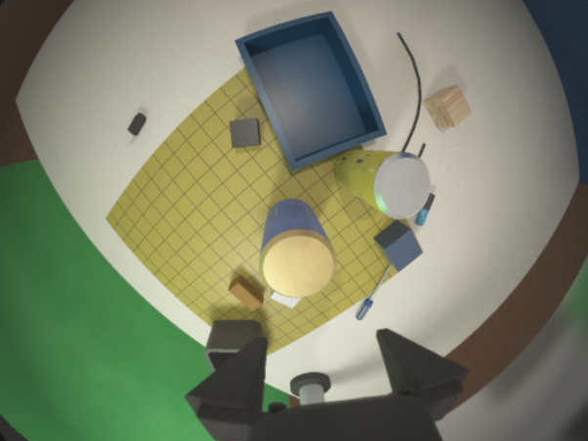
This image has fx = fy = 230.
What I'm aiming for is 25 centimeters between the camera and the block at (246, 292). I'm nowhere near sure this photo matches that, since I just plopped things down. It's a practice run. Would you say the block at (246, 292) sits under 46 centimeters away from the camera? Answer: Yes.
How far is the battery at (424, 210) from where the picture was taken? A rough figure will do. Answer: ~29 centimeters.
